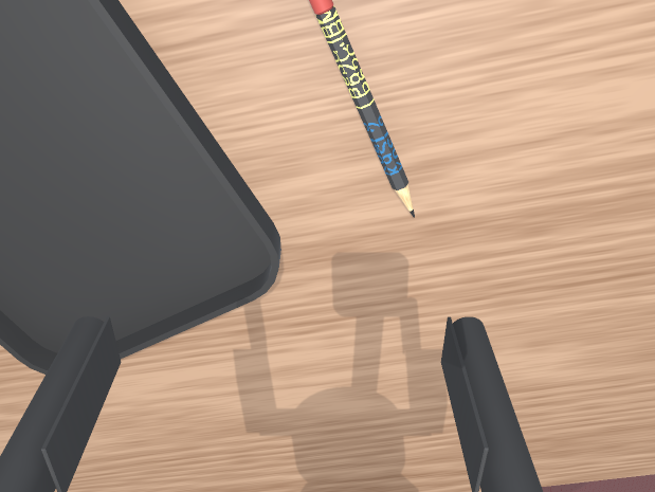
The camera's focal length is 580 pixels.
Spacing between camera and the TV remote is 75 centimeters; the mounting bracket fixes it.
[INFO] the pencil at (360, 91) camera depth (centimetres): 27.2
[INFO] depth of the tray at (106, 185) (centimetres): 30.6
